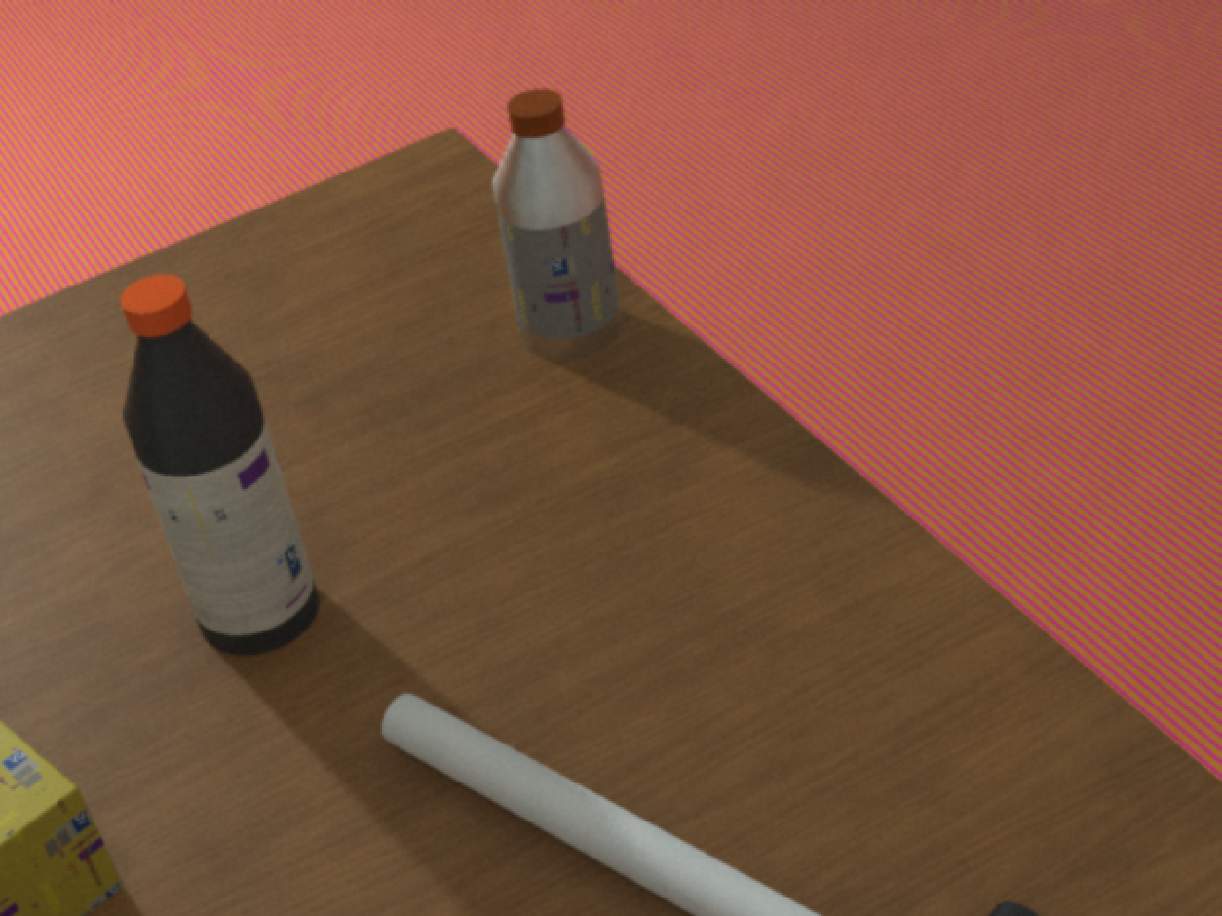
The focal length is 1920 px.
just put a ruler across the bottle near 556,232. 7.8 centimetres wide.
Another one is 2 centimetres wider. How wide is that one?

9.8 centimetres

